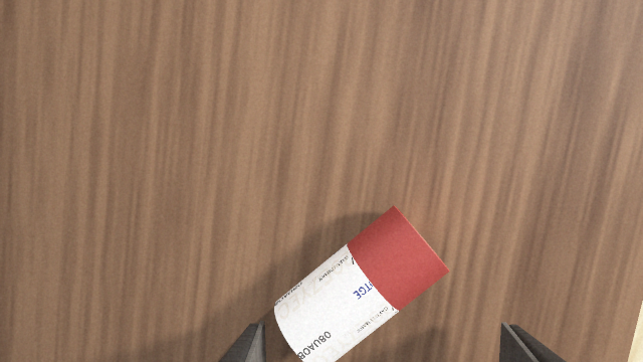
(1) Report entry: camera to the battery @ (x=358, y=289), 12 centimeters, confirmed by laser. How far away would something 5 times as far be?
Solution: 60 centimeters.
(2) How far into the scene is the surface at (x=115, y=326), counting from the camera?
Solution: ~15.1 centimeters.
